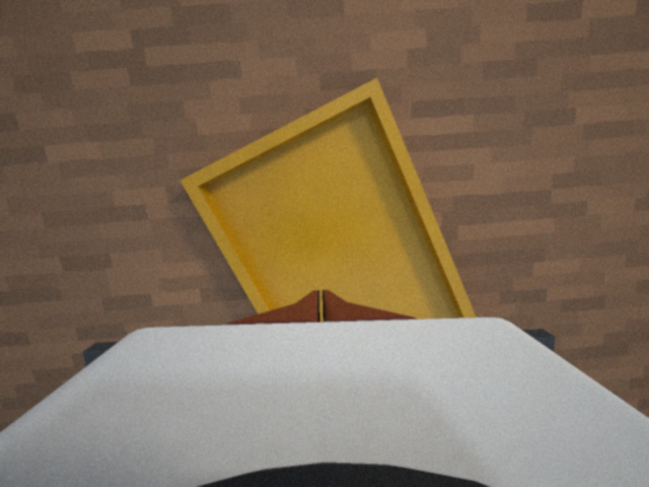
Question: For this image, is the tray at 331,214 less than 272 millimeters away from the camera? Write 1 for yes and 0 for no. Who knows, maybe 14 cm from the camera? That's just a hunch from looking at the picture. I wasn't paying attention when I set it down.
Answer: 1

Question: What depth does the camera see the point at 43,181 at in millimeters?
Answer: Close to 168 millimeters.

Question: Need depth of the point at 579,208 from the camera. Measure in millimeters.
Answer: 182 millimeters or so.

